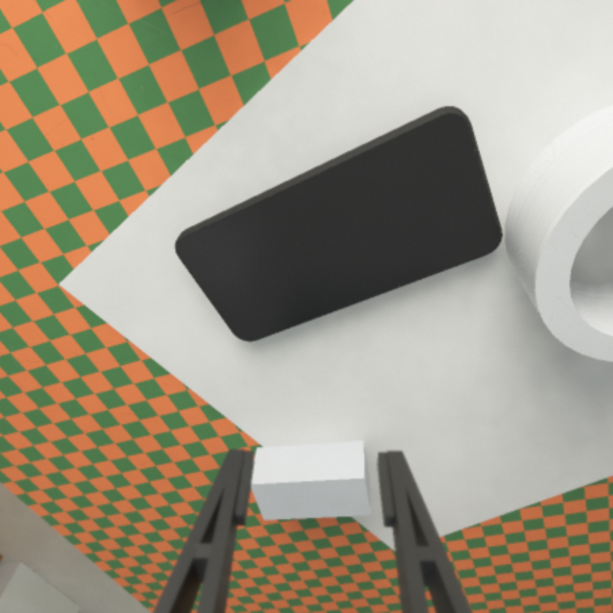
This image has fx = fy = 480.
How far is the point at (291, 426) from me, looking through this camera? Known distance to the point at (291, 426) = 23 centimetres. 23 centimetres
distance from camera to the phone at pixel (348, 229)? 17 centimetres
